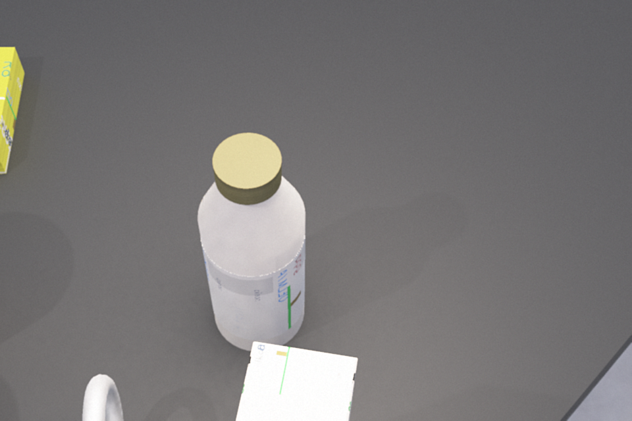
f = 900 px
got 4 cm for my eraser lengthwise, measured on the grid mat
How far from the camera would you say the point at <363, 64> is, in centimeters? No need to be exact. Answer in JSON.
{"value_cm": 62}
